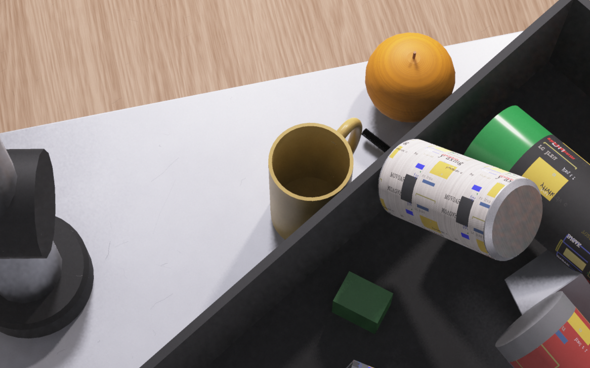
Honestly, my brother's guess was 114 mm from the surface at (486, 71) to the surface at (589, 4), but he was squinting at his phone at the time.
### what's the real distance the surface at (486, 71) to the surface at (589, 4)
About 112 mm, straight-line.

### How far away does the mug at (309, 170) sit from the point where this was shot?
Roughly 1118 mm.

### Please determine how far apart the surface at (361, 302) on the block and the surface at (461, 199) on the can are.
It comes to 160 mm.

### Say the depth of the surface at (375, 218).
I'd estimate 1118 mm.

